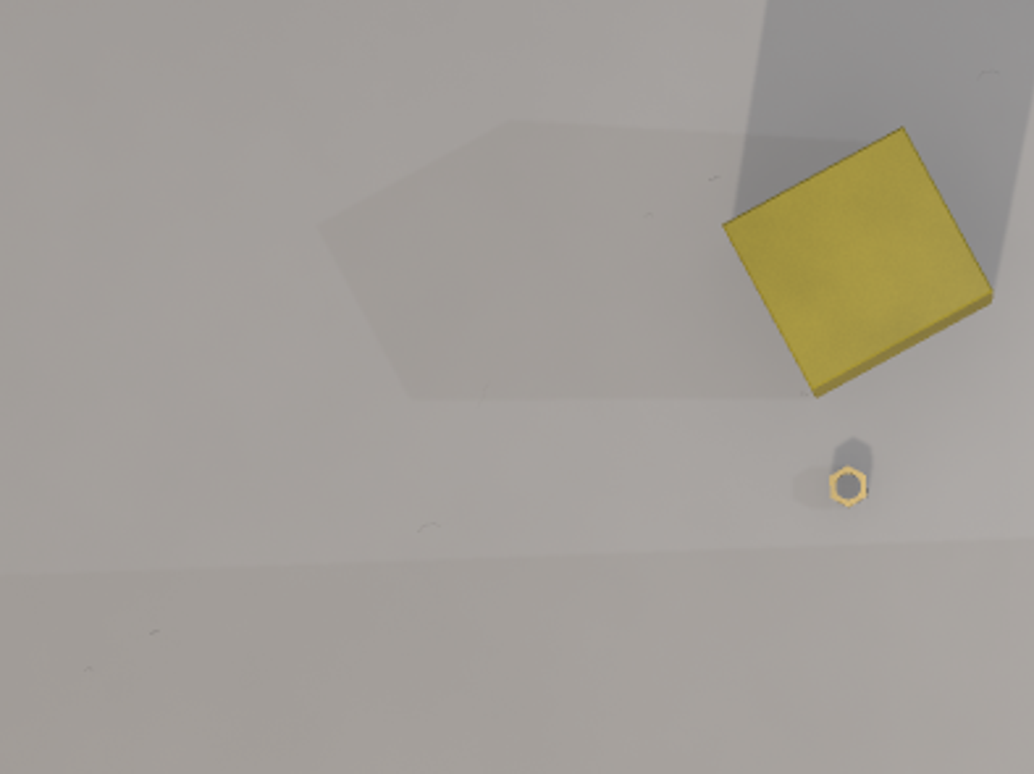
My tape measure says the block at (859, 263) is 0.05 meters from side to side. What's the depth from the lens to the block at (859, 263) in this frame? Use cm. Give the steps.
Real size = 5.0 cm (from the question)
Edges: (771, 310), (950, 212)
Size in the image = √((950 - 771)² + (310 - 212)²) = 204 px
Focal length ≈ 5360 px
Distance from the camera = focal length · real size / size in the image = 5360 · 5.0 / 204 = 131.4 cm
